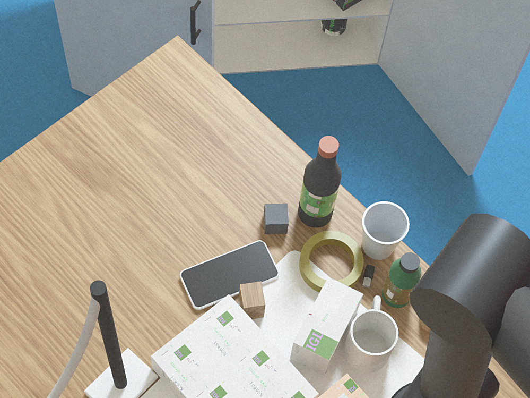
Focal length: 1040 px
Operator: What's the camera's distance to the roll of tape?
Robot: About 1.74 meters
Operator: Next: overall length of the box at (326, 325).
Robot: About 0.14 meters
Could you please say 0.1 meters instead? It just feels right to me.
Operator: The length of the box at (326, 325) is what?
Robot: About 0.14 meters
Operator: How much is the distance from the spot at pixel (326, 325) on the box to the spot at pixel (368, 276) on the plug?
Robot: About 0.15 meters
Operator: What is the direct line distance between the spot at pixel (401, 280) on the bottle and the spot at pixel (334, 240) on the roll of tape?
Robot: About 0.16 meters
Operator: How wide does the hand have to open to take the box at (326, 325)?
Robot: About 0.06 meters
